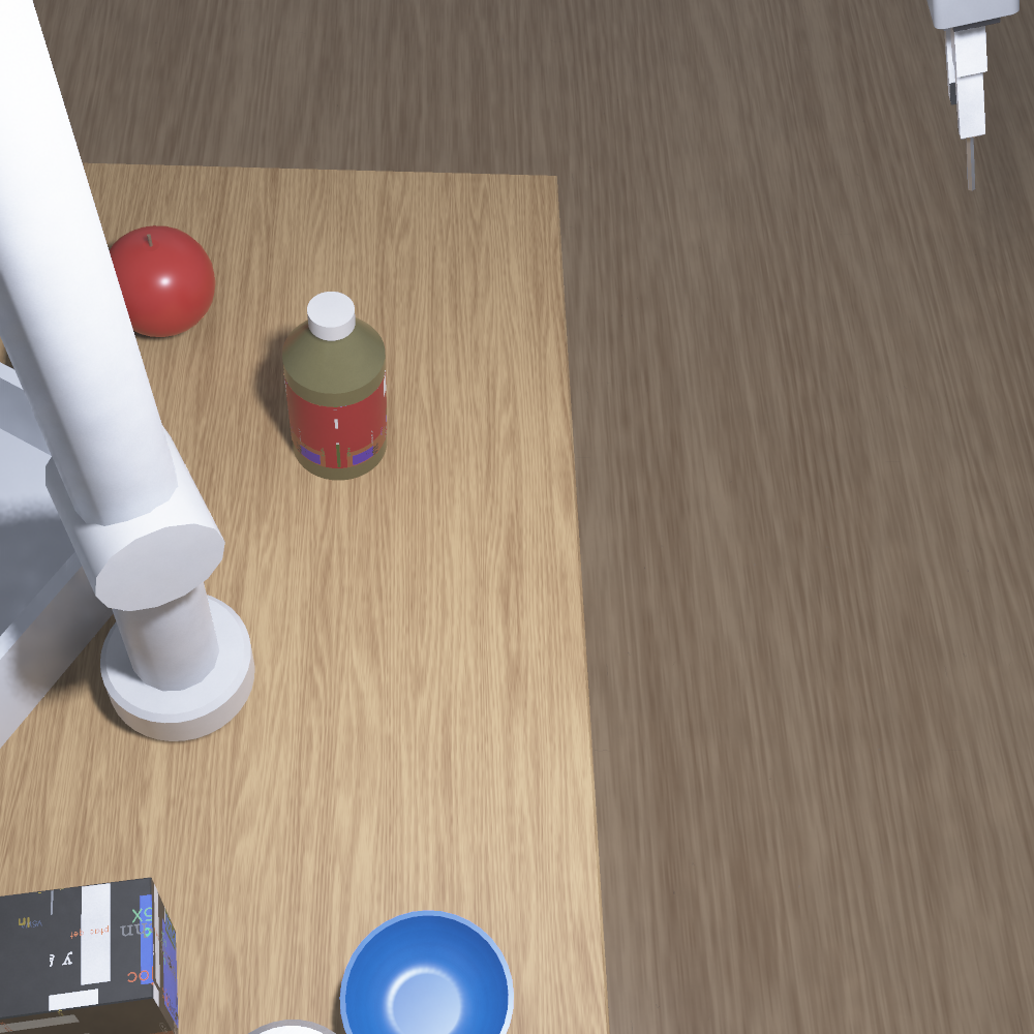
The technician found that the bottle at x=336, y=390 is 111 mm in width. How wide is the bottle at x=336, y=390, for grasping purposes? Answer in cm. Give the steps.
Real size ≈ 11.1 cm (from the question)
No estimate is needed, so the answer is 11.1 cm.
